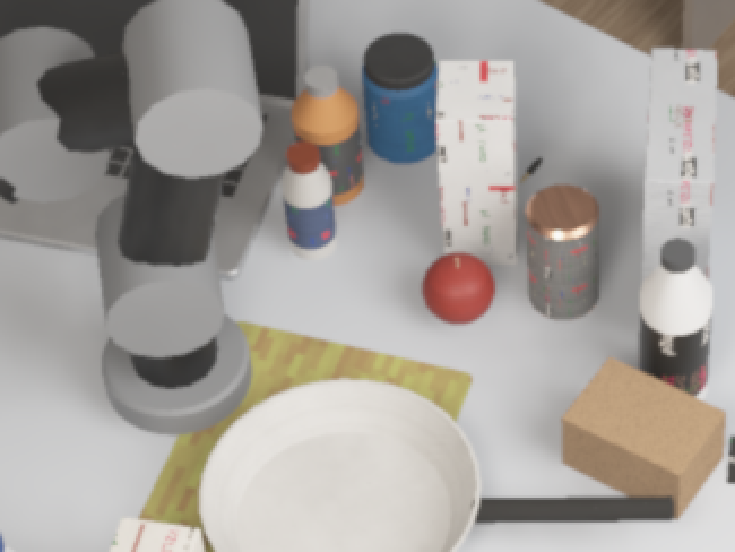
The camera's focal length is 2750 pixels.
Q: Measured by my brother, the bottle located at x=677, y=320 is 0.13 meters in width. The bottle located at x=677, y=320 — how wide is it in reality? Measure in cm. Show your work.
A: Actual span = 13.0 cm (from the question)
So the width is 13.0 cm.
